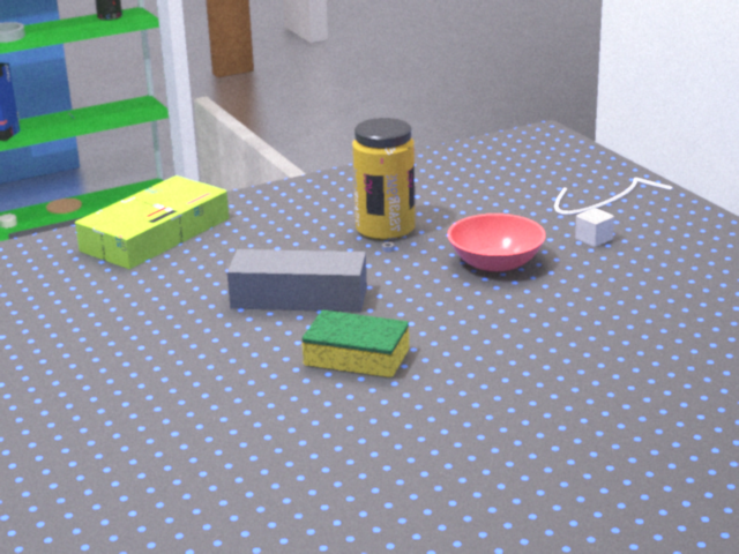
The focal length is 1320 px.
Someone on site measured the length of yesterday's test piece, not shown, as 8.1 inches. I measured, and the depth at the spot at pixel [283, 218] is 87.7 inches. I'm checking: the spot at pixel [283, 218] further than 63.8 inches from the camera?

Yes

